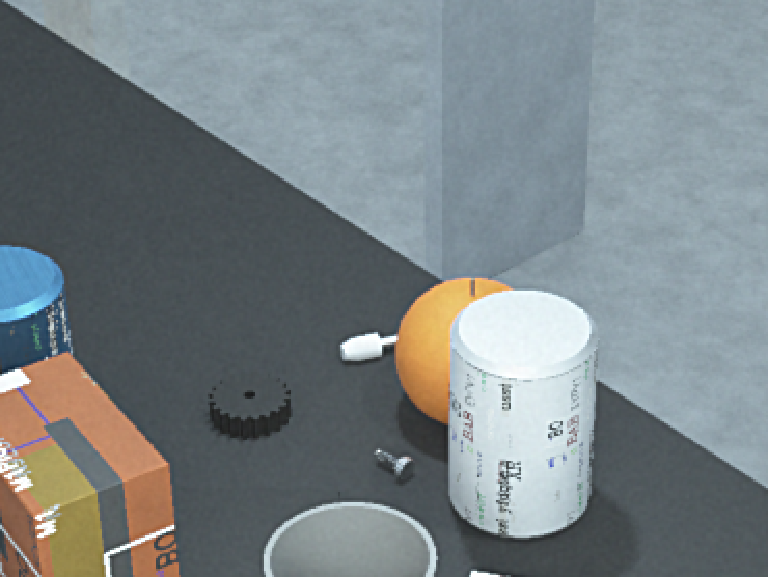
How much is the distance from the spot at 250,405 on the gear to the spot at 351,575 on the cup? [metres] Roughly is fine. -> 0.18 metres
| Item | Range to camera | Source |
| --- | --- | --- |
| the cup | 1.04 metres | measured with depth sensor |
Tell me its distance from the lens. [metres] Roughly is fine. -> 1.04 metres
